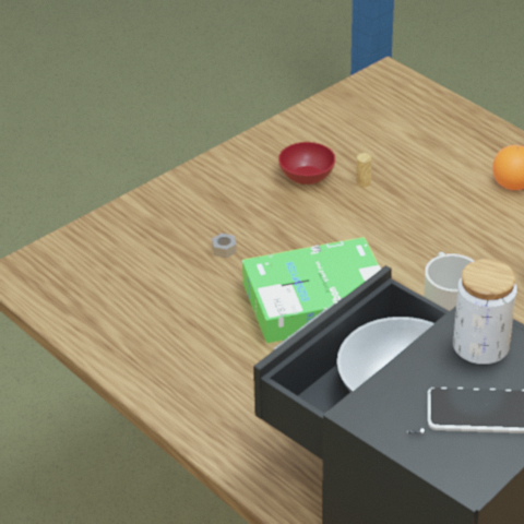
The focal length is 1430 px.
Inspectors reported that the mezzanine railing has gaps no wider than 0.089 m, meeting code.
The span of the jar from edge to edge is 0.07 m.
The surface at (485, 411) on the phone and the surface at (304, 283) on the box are 0.56 m apart.
